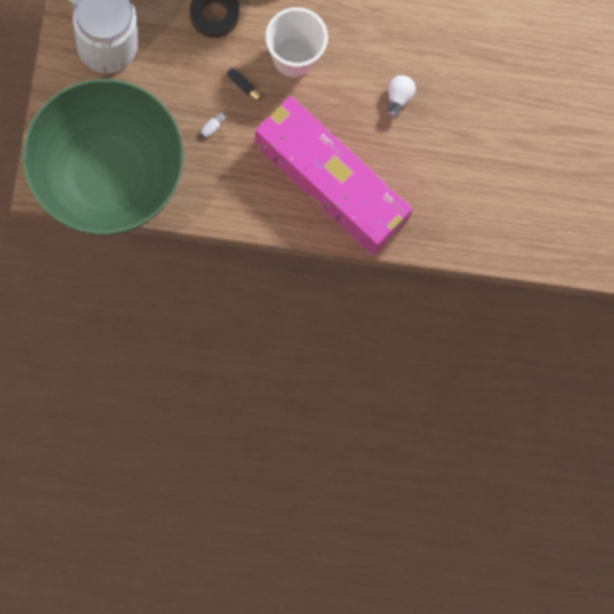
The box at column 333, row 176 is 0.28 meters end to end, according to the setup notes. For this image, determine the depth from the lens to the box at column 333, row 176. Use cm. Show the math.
Real size = 28.0 cm, as given
Edges: (270, 117), (393, 233)
Size in the image = sqrt((393 - 270)**2 + (233 - 117)**2) = 169 px
Focal length ~ 2270 px
Distance from the camera = focal length * real size / size in the image = 2270 * 28.0 / 169 = 376.1 cm
